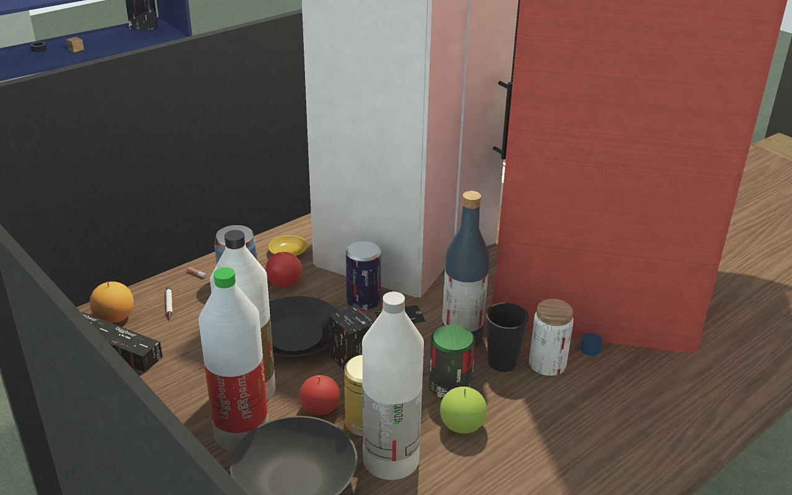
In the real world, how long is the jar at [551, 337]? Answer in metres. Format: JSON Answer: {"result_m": 0.14}
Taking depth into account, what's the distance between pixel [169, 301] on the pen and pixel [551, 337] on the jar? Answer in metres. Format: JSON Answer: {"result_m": 0.73}
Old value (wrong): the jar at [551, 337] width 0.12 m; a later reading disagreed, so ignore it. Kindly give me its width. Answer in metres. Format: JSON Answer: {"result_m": 0.06}
